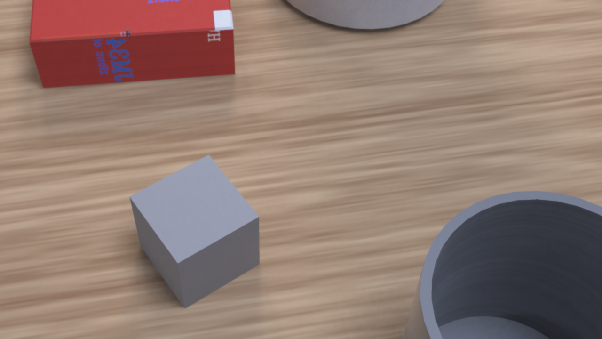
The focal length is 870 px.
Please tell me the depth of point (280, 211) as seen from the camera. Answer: 0.342 metres.
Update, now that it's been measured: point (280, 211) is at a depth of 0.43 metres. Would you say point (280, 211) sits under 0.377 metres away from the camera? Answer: No.
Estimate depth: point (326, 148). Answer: 0.454 metres.
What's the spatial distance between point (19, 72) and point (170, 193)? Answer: 0.149 metres.
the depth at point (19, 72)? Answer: 0.478 metres.
